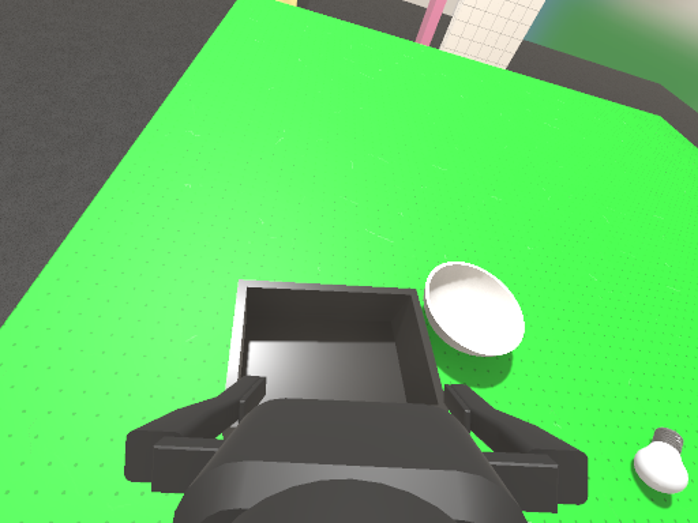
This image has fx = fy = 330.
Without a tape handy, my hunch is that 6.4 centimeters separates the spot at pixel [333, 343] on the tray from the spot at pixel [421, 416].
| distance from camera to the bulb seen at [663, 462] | 23.2 centimeters |
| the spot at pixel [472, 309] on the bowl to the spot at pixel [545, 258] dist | 15.1 centimeters |
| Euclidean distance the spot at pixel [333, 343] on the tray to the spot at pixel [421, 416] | 17.7 centimeters |
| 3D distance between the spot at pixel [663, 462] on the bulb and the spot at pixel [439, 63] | 74.3 centimeters |
